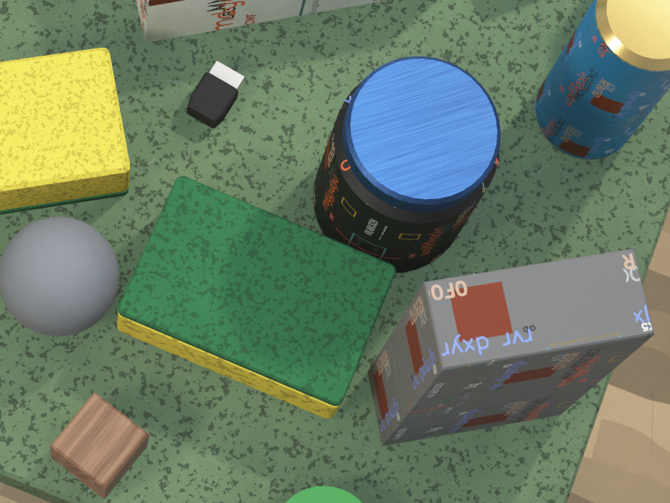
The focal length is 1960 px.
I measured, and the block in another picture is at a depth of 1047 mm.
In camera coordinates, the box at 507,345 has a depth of 802 mm.
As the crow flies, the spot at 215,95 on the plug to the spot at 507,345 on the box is 252 mm.
